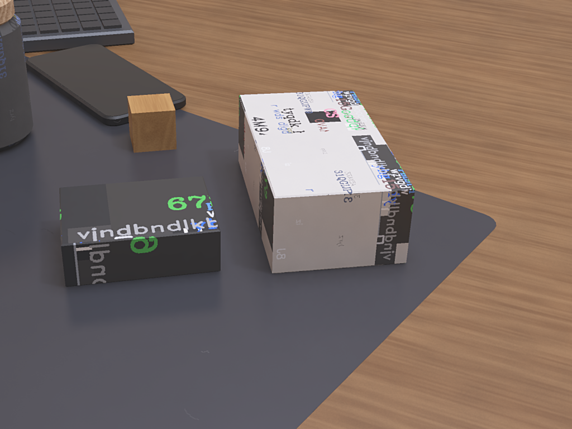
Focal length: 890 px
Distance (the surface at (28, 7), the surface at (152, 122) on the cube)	302 millimeters
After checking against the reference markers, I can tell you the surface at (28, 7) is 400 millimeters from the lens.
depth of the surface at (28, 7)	400 millimeters
